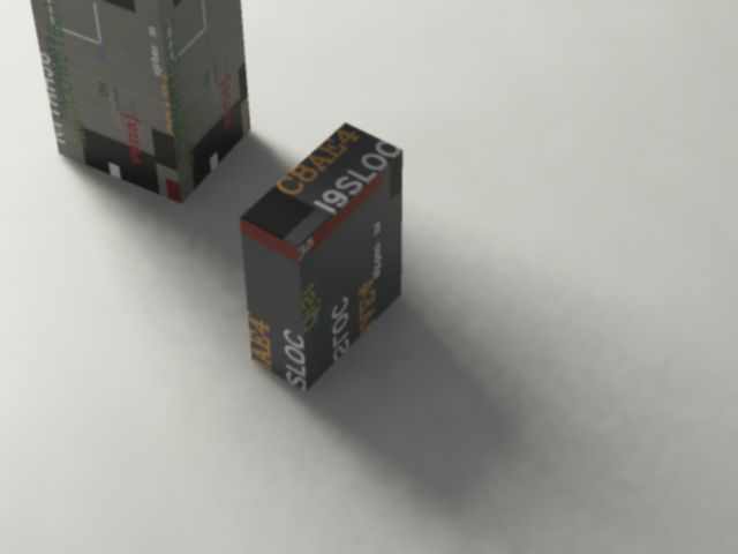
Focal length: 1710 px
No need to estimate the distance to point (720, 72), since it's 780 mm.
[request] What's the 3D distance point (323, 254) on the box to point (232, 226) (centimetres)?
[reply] approx. 11 cm
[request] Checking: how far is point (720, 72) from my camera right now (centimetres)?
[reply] 78 cm
